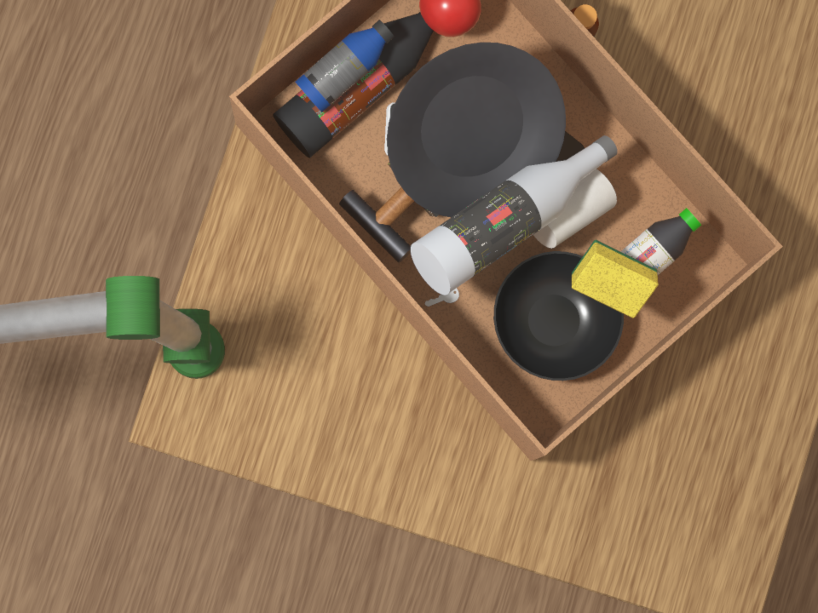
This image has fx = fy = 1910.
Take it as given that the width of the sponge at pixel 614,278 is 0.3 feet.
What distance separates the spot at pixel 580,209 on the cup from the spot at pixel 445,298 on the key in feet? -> 1
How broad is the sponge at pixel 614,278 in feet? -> 0.3
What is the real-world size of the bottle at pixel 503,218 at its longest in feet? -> 1.4
